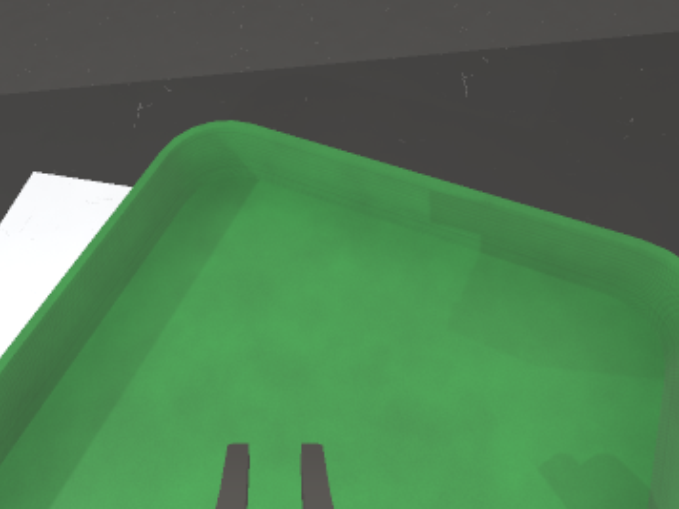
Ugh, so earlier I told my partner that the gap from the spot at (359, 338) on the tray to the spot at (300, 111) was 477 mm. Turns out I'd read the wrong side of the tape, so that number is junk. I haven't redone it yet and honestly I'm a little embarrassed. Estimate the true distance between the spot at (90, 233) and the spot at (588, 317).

241 mm

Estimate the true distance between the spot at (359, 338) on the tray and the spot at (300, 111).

149 mm

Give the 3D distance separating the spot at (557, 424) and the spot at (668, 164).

159 mm

